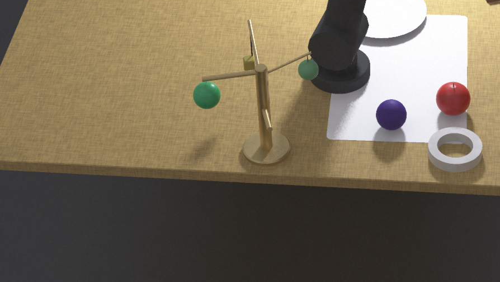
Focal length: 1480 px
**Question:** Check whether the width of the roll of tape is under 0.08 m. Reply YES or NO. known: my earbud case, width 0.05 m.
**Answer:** NO.

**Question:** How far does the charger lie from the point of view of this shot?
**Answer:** 3.2 m.

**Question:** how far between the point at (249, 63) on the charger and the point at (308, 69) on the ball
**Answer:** 0.22 m.

